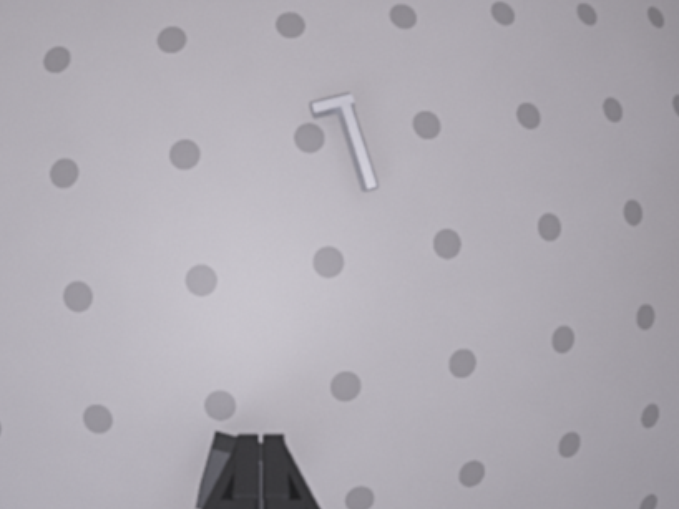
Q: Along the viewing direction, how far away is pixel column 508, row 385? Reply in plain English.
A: Its depth is about 8.9 inches.
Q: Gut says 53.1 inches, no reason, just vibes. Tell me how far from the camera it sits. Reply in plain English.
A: Estimated at 8.9 inches.
